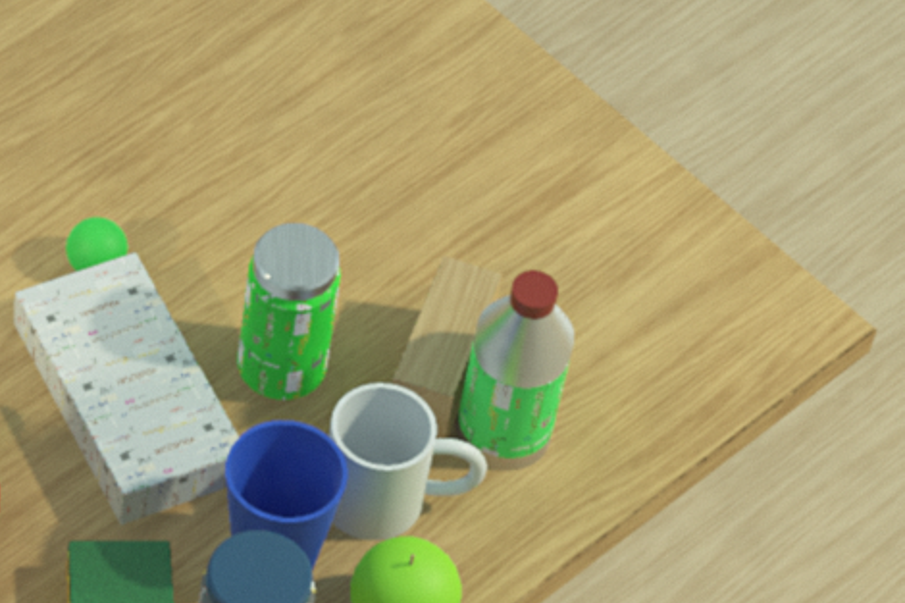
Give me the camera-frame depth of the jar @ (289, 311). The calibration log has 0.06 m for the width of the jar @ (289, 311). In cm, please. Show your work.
Real size ≈ 6.0 cm (from the question)
Edges: (245, 305), (334, 317)
Apparent size = √((334 - 245)² + (317 - 305)²) = 90 px
Focal length ≈ 3970 px
Depth = focal length × real size / apparent size = 3970 × 6.0 / 90 = 264.7 cm
